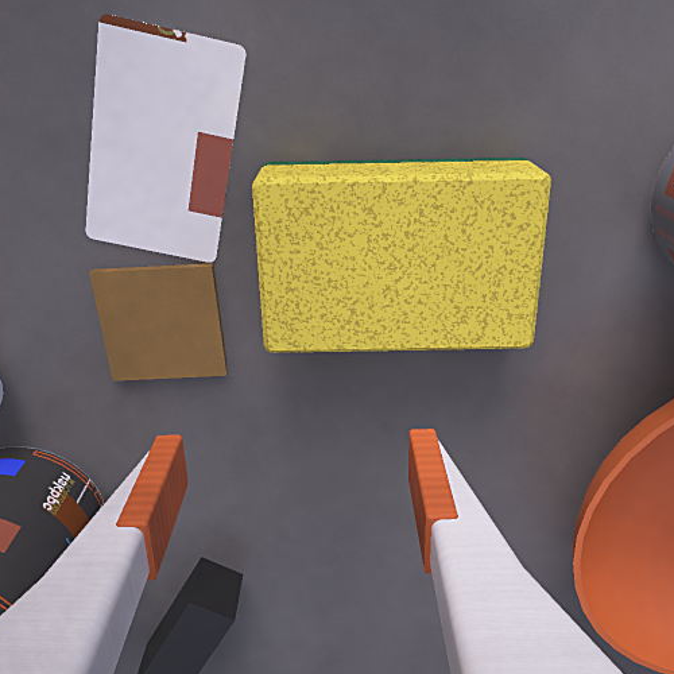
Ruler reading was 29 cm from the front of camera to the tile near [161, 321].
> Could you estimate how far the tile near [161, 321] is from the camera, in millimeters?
290 millimetres
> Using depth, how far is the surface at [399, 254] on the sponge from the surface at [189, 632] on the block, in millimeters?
216 millimetres
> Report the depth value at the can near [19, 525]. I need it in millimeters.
276 millimetres
